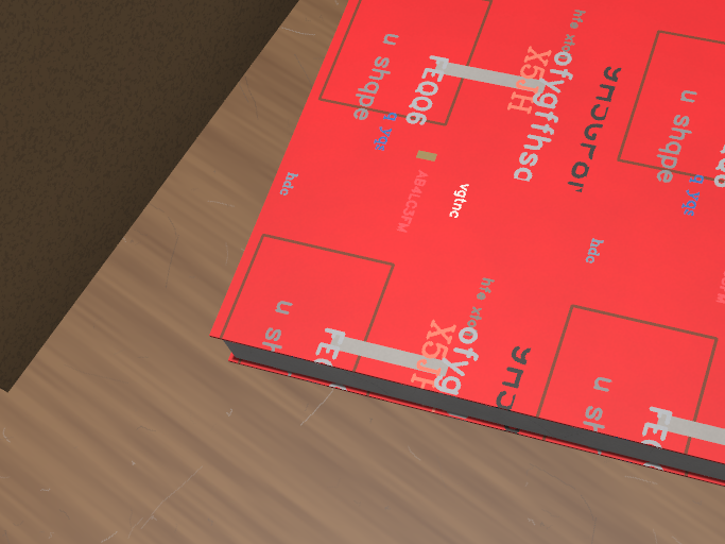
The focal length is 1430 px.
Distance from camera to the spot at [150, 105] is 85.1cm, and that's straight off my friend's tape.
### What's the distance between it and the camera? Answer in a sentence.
The depth is 85.1cm.

